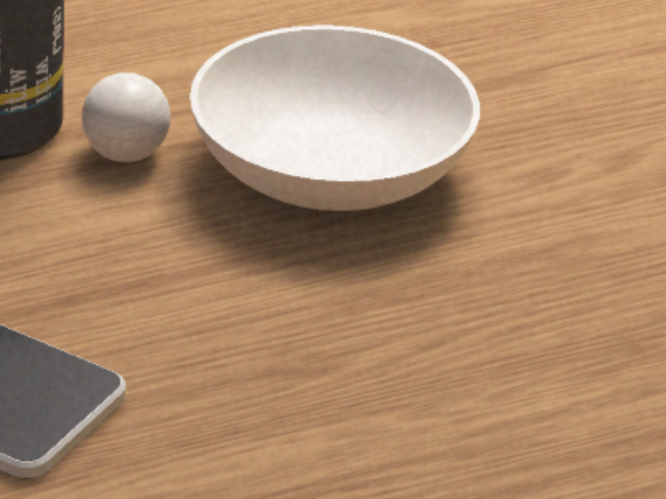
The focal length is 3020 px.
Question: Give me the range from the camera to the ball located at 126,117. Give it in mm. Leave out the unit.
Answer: 1324

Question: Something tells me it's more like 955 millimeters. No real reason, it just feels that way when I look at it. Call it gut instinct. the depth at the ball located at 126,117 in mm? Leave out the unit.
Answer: 1324

